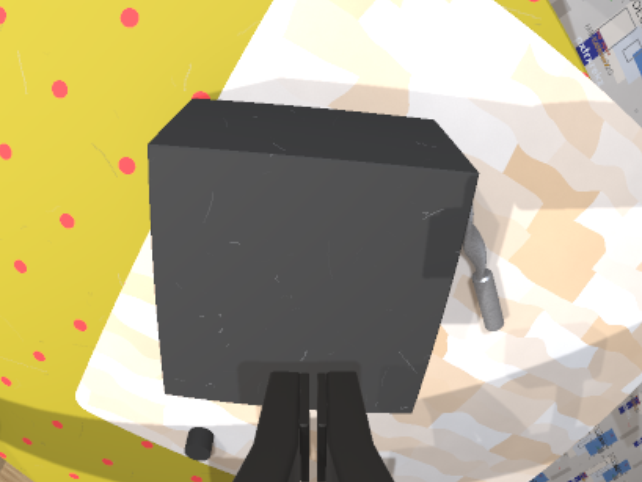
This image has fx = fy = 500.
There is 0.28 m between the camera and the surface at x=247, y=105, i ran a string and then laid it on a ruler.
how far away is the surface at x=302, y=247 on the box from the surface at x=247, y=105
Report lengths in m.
Straight line: 0.099 m.
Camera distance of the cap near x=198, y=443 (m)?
Depth: 0.412 m.
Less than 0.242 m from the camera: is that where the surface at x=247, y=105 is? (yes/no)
No.
